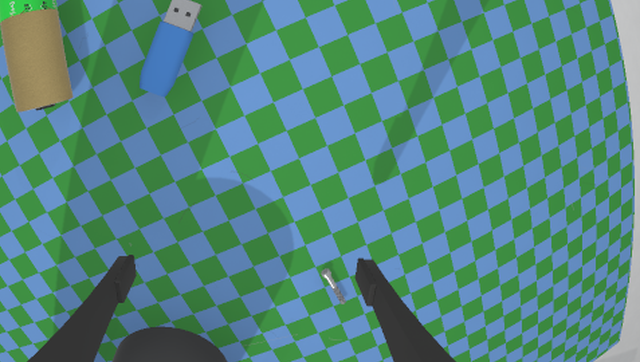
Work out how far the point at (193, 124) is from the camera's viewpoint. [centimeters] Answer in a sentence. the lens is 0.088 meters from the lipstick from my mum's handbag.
The point at (193, 124) is at a depth of 16.6cm.
